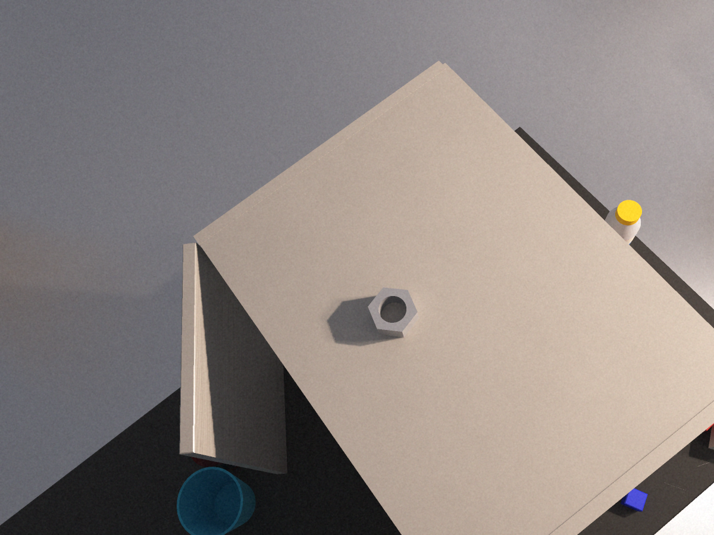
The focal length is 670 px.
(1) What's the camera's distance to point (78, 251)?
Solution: About 1878 mm
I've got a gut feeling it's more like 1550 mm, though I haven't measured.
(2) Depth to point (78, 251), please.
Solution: About 1878 mm
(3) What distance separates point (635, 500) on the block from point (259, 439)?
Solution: About 467 mm
